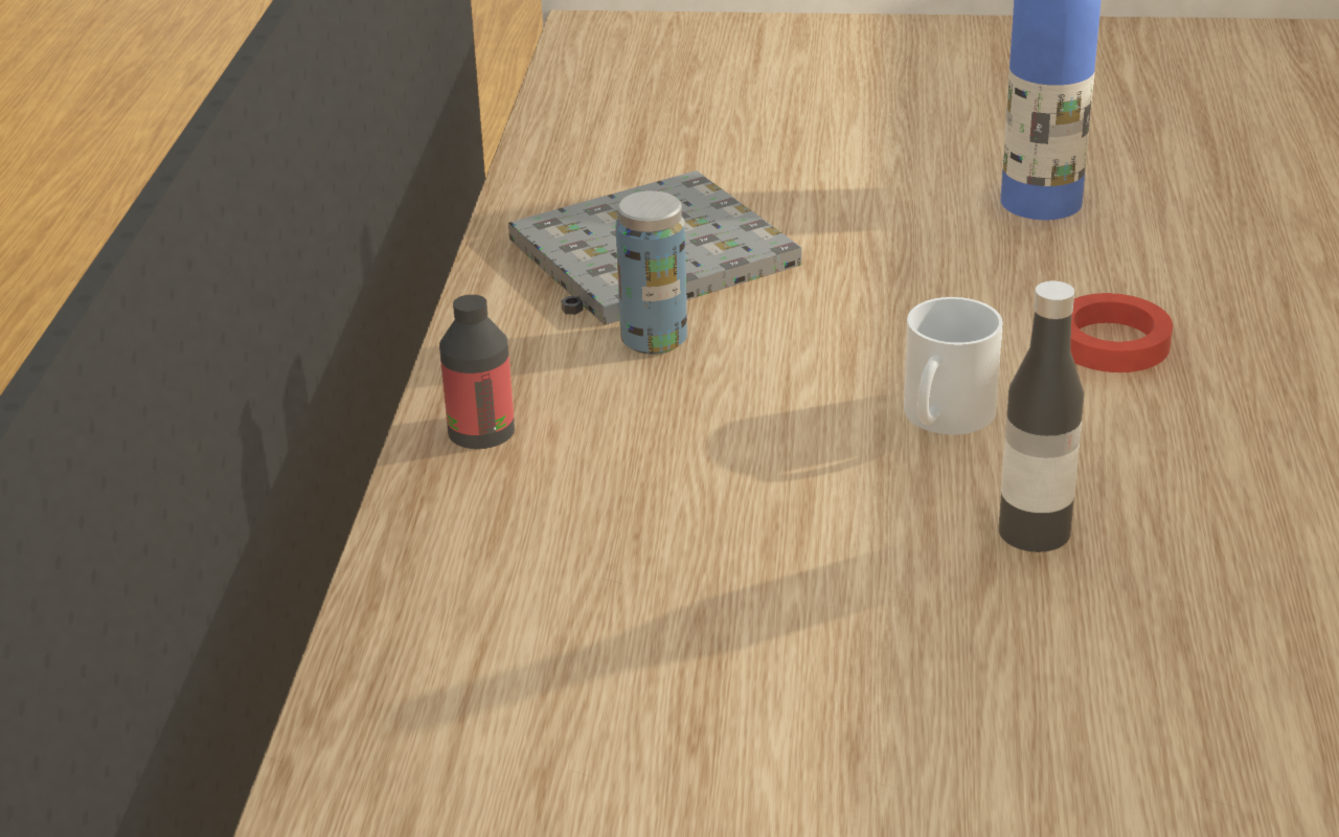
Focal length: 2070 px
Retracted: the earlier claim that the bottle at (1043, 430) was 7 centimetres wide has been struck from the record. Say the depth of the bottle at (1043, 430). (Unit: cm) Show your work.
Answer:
Physical size ≈ 5.8 cm
Edges: (1006, 413), (1080, 419)
Size in pixels = √((1080 - 1006)² + (419 - 413)²) = 74 px
Distance = focal length · physical size / size in pixels = 2070 · 5.8 / 74 = 162.2 cm
